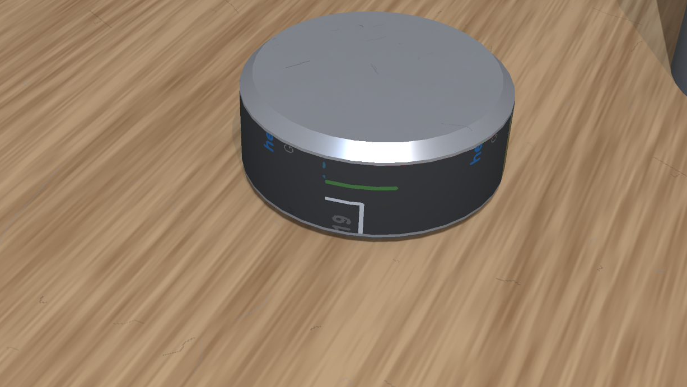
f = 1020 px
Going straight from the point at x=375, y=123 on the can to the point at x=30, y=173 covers 0.12 metres.
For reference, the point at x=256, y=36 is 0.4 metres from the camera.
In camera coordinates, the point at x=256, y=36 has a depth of 0.4 metres.
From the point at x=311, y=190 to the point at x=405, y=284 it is 0.04 metres.
